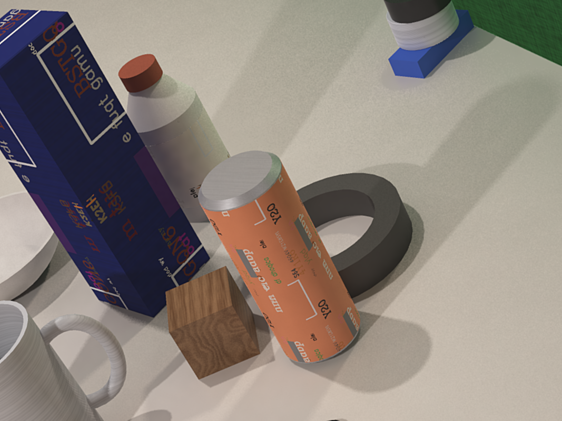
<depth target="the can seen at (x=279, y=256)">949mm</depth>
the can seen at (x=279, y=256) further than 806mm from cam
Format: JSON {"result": true}
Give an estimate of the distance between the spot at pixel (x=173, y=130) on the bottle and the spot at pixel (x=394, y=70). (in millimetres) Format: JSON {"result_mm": 258}
